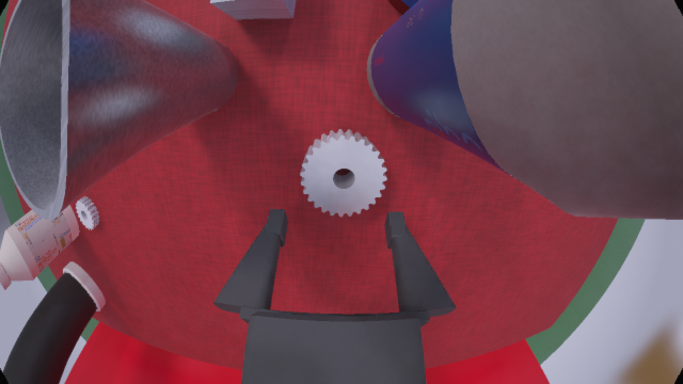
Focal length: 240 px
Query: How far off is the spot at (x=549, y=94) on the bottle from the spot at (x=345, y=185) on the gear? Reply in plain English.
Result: The straight-line distance between the spot at (x=345, y=185) on the gear and the spot at (x=549, y=94) on the bottle is 119 mm.
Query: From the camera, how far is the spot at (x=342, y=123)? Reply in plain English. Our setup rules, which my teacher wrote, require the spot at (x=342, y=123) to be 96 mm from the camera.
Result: Along the camera's viewing axis, the spot at (x=342, y=123) is 136 mm out.
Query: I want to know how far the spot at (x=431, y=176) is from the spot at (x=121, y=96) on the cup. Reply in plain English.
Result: Between the spot at (x=121, y=96) on the cup and the spot at (x=431, y=176), the distance is 162 mm.
